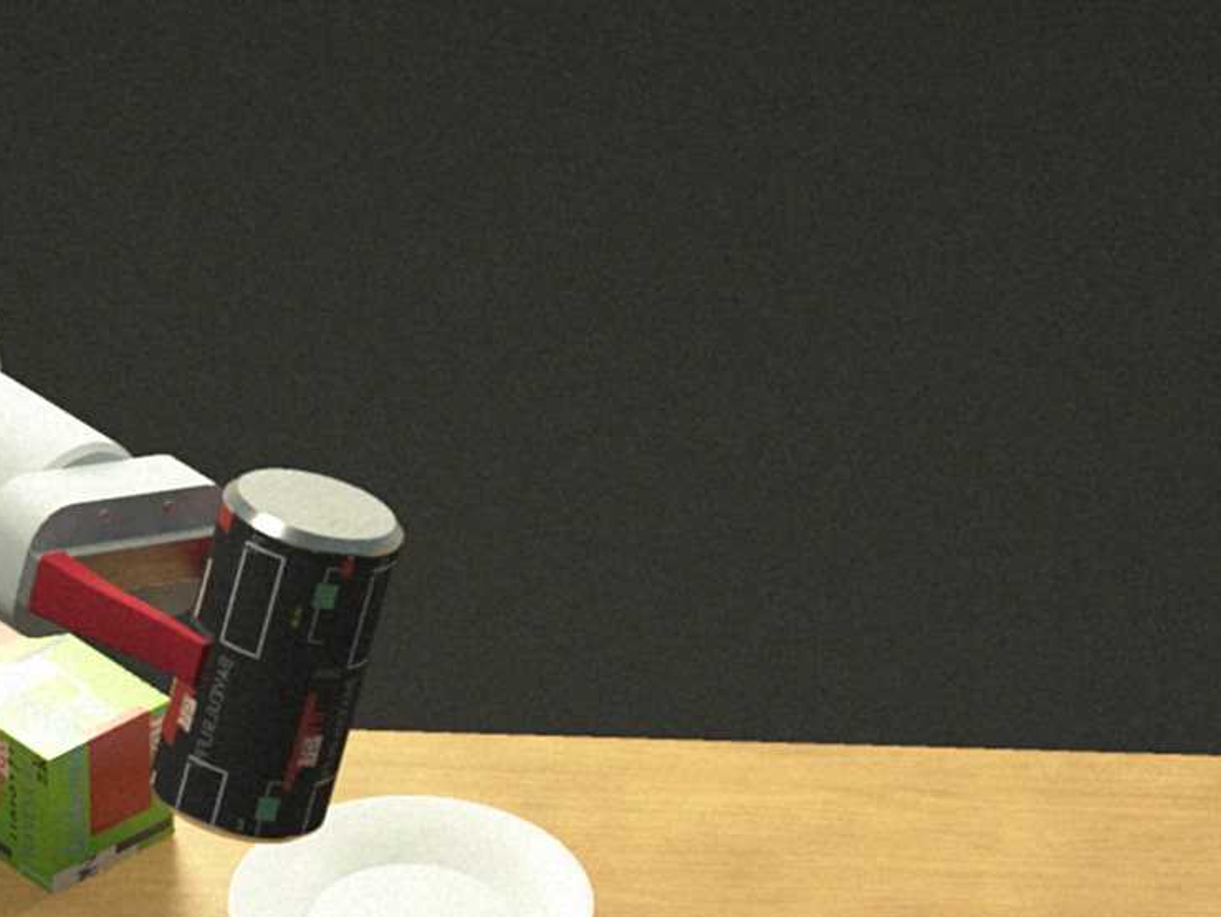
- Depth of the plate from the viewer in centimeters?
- 251 cm
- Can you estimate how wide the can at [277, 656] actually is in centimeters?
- 6 cm
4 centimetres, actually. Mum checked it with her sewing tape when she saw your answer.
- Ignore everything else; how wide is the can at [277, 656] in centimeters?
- 4 cm
